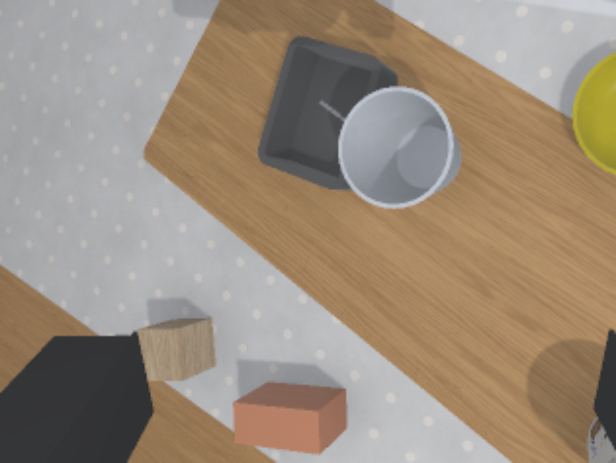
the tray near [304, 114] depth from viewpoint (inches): 18.8
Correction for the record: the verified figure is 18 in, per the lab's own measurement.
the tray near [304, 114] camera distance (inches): 18
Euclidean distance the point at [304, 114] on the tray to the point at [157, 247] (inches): 8
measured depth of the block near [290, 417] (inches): 16.6
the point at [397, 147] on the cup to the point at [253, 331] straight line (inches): 8.4
